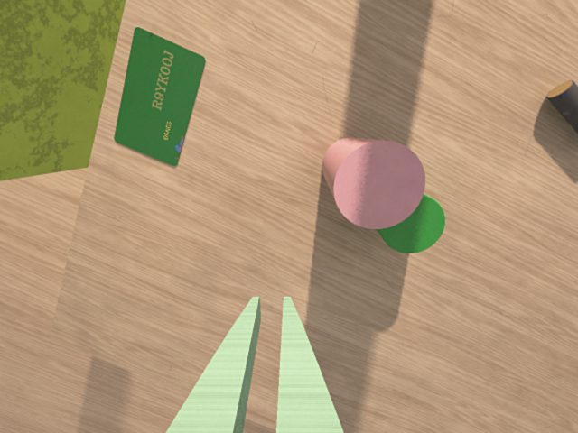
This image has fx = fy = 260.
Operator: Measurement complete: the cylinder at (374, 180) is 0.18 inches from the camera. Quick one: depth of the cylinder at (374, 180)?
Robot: It looks closer to 4.8 inches, so I'd double-check that 0.18 inches.
